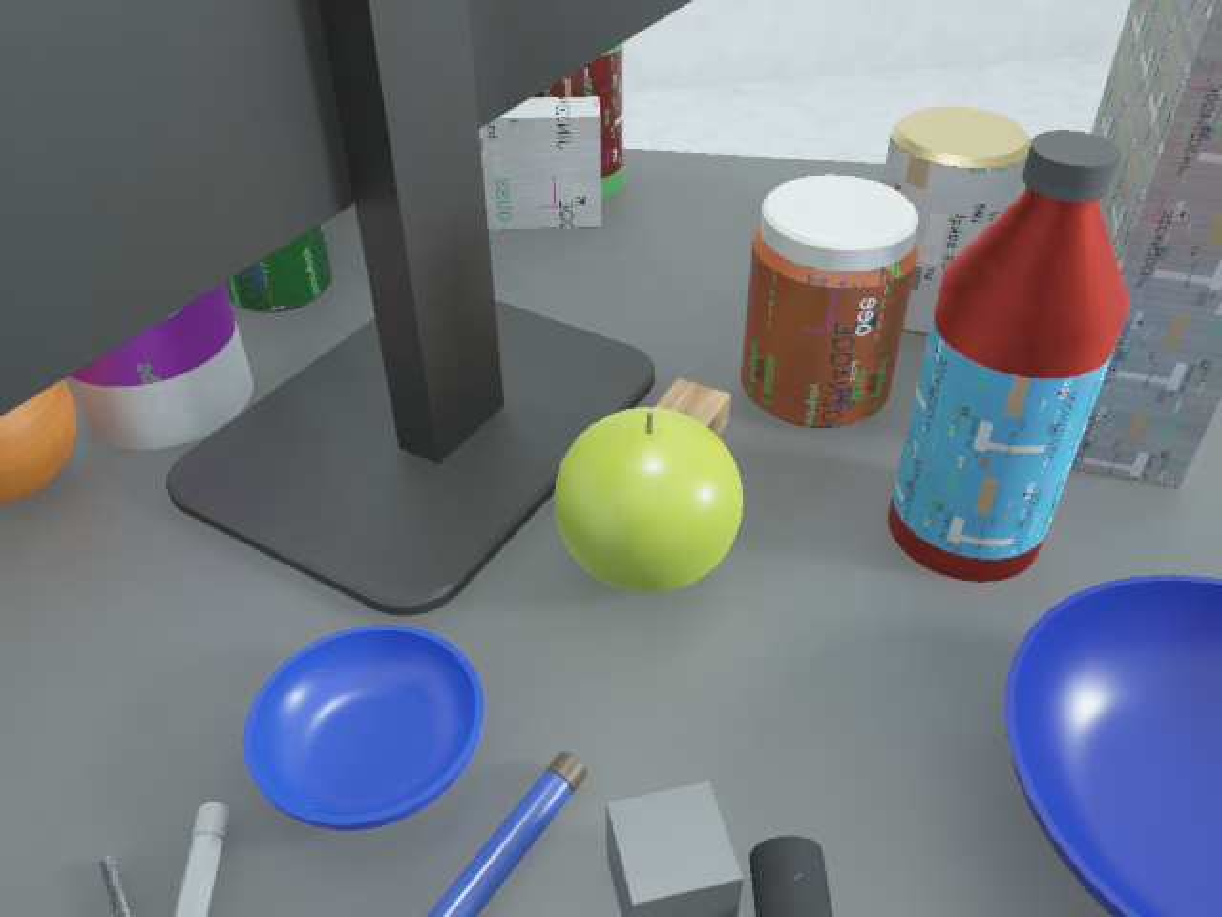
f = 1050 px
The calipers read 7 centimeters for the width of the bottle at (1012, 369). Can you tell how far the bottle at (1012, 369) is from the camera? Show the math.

Real span: about 7.0 cm (your figure)
Endpoints: (932, 323), (1101, 385)
Apparent span = sqrt((1101 - 932)^2 + (385 - 323)^2) = 180 px
Depth = focal length * real span / apparent span = 1050 * 7.0 / 180 = 40.8 cm
